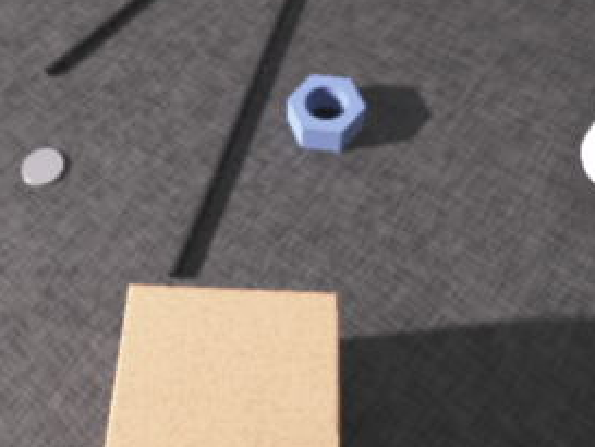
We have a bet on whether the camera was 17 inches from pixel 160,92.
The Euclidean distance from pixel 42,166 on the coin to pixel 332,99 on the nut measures 5.9 inches.
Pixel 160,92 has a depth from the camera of 14.5 inches.
